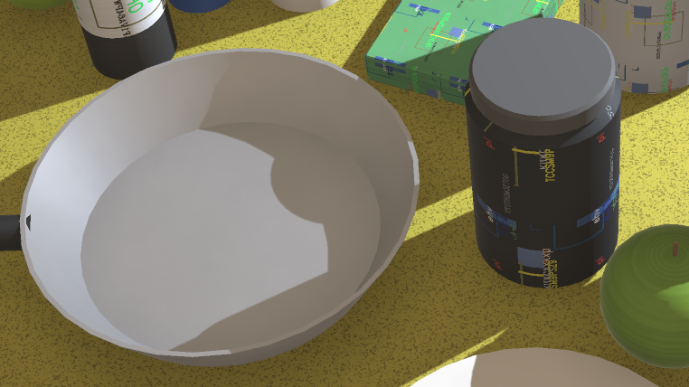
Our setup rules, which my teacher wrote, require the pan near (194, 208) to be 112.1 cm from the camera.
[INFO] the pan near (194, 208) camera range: 100.7 cm.
